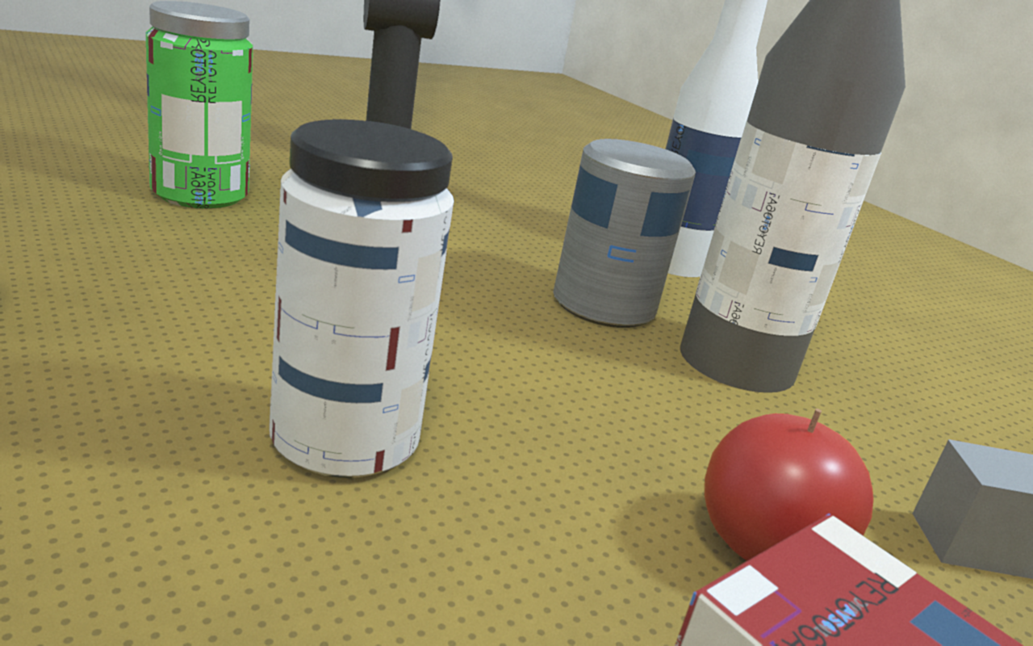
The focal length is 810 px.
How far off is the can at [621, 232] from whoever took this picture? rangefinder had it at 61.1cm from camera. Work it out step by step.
Distance = 61.1 cm (your figure)
Answer: 61.1 cm
